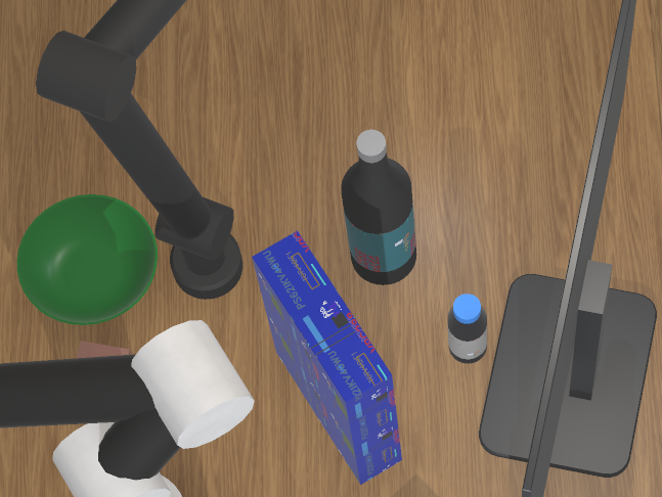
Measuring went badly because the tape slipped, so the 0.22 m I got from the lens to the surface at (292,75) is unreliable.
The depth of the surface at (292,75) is 2.68 m.
